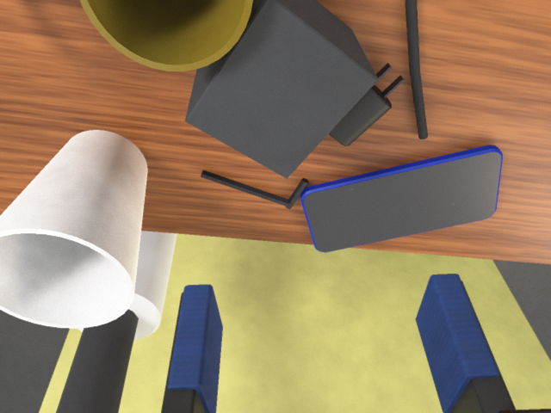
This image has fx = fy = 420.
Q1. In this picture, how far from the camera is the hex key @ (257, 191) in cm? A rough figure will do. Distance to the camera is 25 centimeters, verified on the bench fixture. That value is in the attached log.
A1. 25 centimeters

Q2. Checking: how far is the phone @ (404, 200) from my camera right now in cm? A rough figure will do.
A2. 26 centimeters

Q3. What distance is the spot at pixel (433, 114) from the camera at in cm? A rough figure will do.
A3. 22 centimeters

